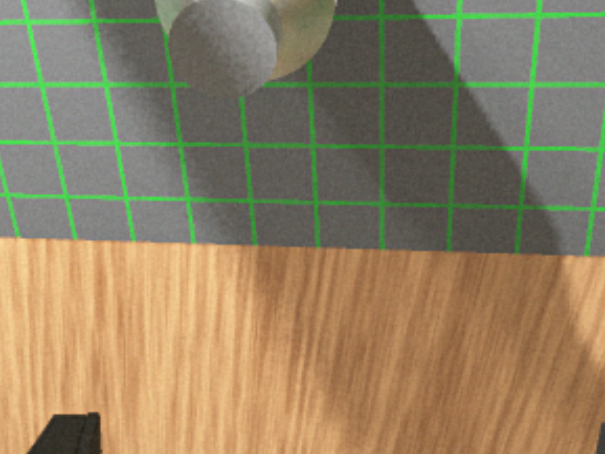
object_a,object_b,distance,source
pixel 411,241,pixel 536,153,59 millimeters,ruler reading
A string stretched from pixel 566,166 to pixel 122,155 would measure 164 millimeters.
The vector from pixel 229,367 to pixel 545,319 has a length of 136 millimeters.
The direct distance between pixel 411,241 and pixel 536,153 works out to 59 millimeters.
